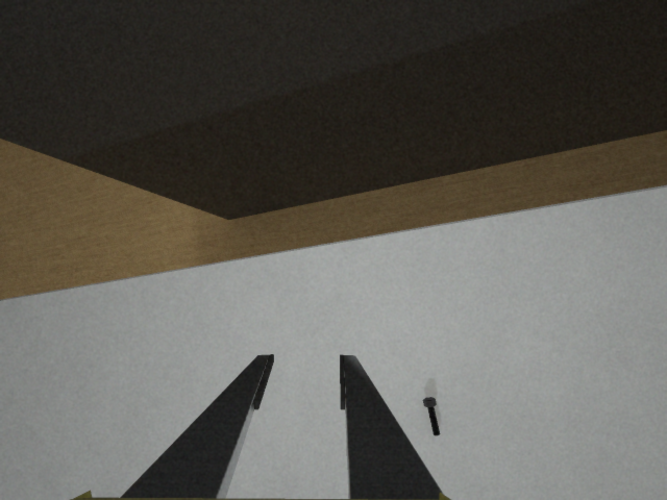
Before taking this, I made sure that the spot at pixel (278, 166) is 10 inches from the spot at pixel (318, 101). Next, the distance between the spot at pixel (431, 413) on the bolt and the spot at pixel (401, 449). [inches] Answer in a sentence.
The direct distance between the spot at pixel (431, 413) on the bolt and the spot at pixel (401, 449) works out to 8 inches.

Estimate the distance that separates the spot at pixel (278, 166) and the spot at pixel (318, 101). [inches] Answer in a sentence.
The vector from the spot at pixel (278, 166) to the spot at pixel (318, 101) has a length of 10 inches.

